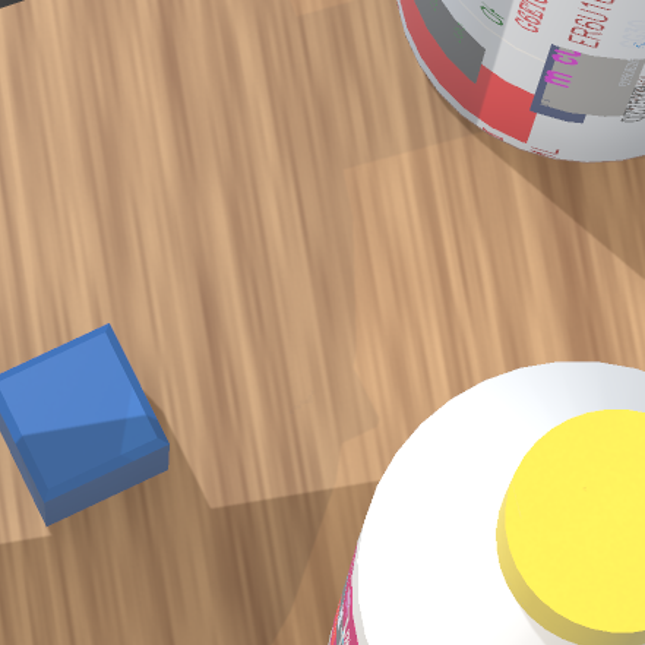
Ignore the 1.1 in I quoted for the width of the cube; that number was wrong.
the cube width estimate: 0.9 in
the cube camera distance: 24.9 in
